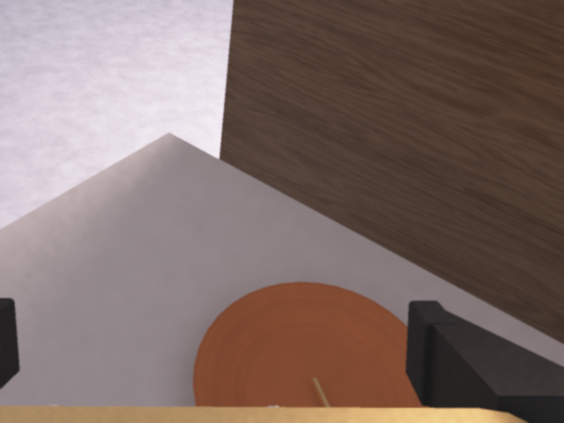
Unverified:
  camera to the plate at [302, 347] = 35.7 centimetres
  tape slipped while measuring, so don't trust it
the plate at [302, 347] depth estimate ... 47.2 centimetres
